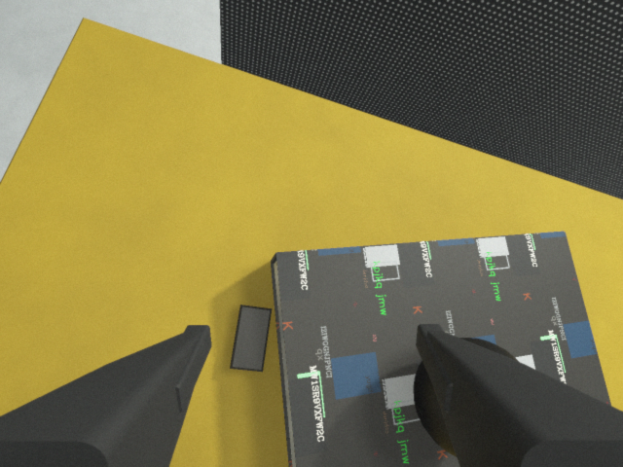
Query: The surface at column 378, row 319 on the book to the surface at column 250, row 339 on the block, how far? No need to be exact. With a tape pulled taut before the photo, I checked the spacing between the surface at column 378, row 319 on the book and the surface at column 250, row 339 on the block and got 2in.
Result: 2in
